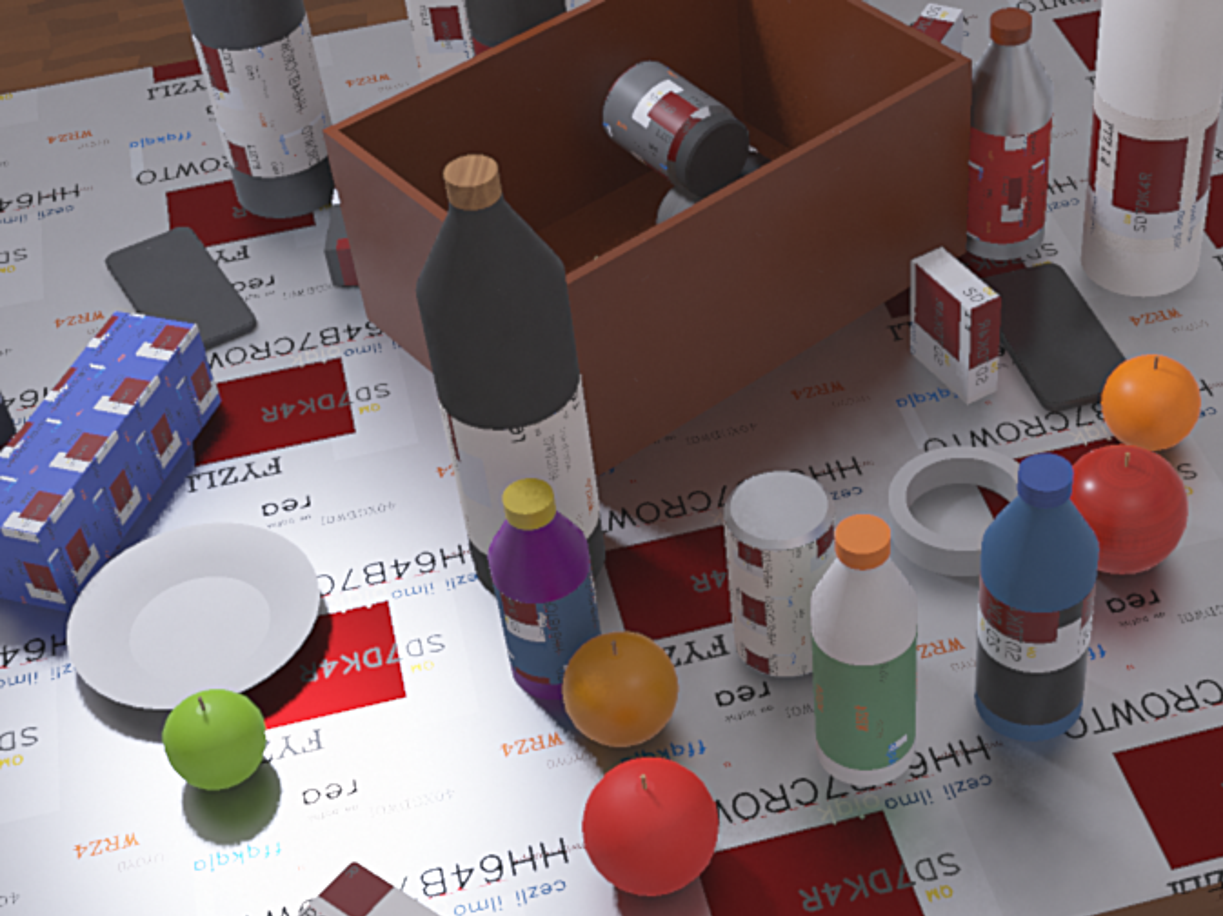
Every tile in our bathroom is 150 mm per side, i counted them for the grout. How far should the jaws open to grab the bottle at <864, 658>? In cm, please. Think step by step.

Distance ≈ 113.2 cm
Endpoints: (813, 649), (916, 649)
Apparent size = 916 − 813 = 103 px
Focal length ≈ 2020 px
True size = distance × apparent size ÷ focal length = 113.2 × 103 ÷ 2020 = 5.8 cm
